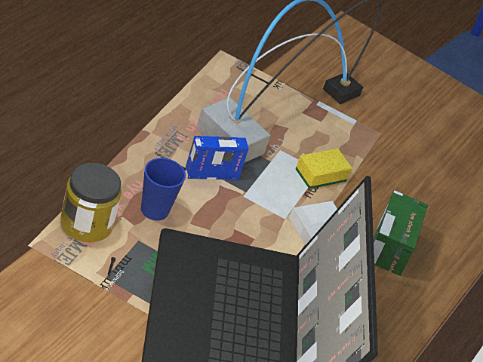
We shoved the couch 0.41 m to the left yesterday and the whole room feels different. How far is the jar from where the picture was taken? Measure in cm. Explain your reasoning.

Real span ≈ 8.5 cm
Endpoints: (64, 197), (117, 207)
Apparent span = √((117 − 64)² + (207 − 197)²) = 54 px
Focal length ≈ 1160 px
Distance from the camera = focal length × real span ÷ apparent span = 1160 × 8.5 ÷ 54 = 182.6 cm
